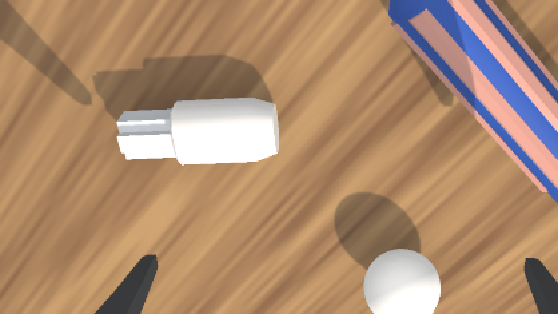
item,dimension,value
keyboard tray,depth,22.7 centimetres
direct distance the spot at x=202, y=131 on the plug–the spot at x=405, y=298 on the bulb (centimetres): 7.5
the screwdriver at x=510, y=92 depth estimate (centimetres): 14.7
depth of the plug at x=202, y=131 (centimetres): 16.6
